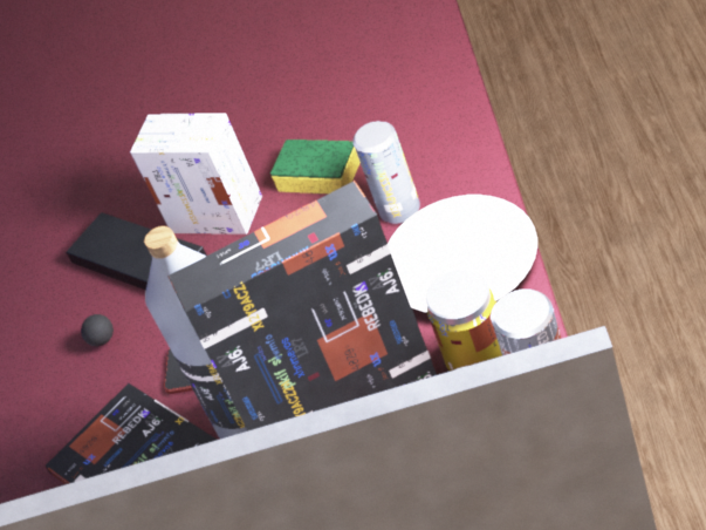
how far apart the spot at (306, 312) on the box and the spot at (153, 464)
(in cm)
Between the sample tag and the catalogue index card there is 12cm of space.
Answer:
46.9
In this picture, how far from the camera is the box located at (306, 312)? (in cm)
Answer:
160.7
